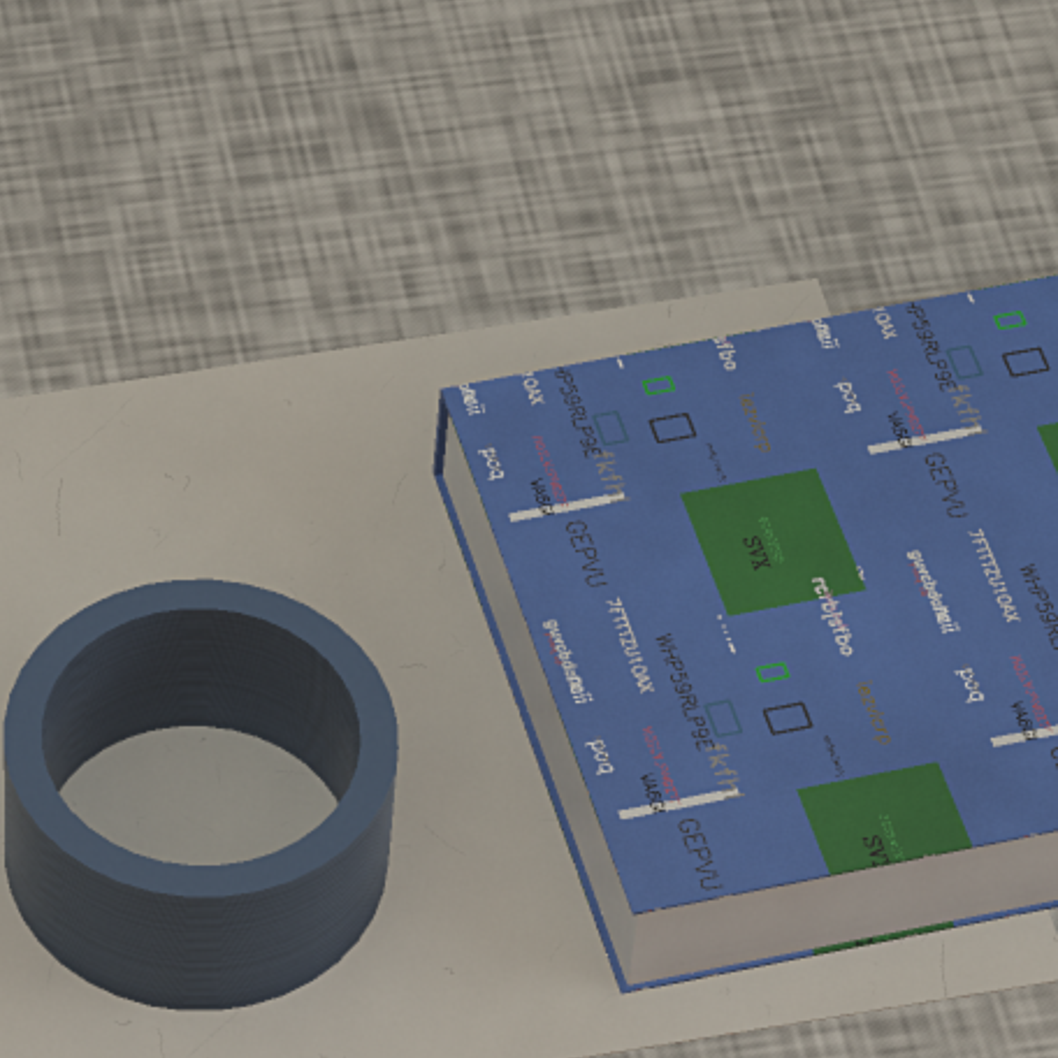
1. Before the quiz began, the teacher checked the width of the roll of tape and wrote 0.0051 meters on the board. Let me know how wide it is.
That 0.0051 meters doesn't fit this picture. I'd estimate 0.1 meters.
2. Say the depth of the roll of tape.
Maybe 1.4 meters.
